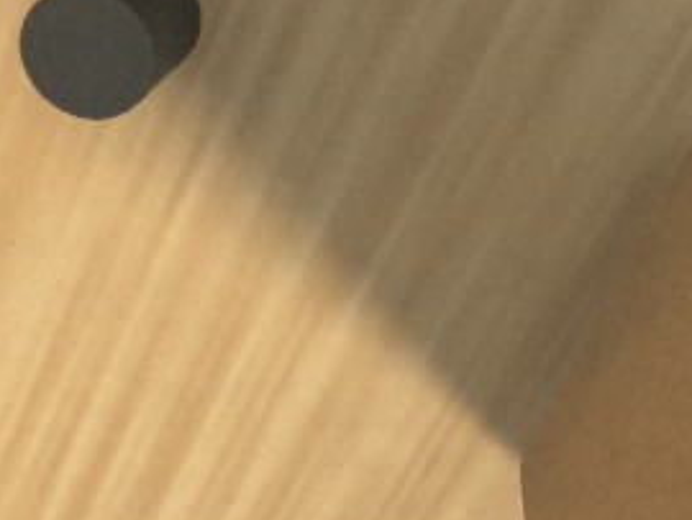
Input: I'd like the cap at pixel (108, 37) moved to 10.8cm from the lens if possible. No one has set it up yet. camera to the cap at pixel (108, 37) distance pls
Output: 15.1cm
